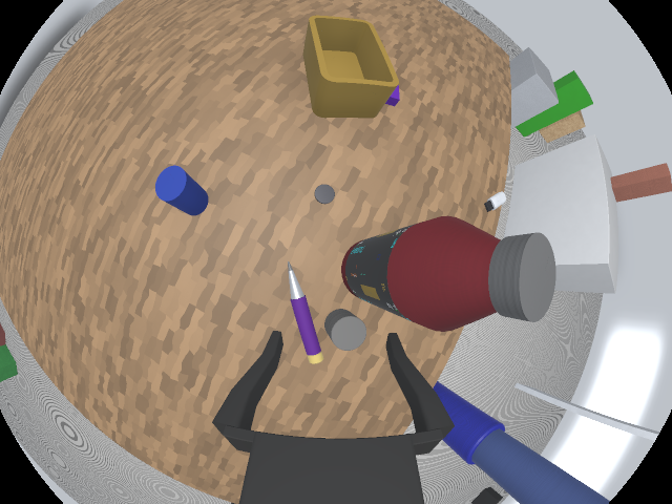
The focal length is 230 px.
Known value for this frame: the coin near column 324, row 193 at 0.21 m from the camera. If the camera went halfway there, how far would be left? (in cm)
10.5 centimeters
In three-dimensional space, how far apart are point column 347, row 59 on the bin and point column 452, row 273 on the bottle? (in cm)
29.5 centimeters
